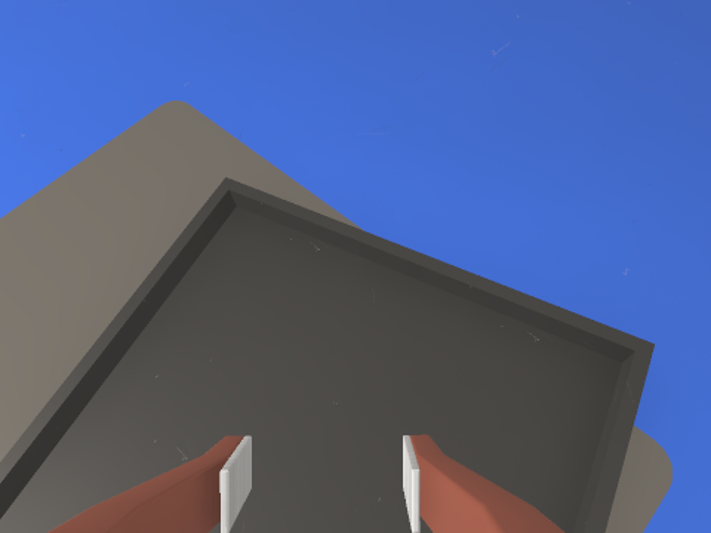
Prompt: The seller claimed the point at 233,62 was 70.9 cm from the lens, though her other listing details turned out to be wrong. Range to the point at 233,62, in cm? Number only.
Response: 28.7

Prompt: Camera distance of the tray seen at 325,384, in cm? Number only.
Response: 18.8

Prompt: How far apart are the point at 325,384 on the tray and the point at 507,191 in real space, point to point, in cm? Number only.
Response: 11.6

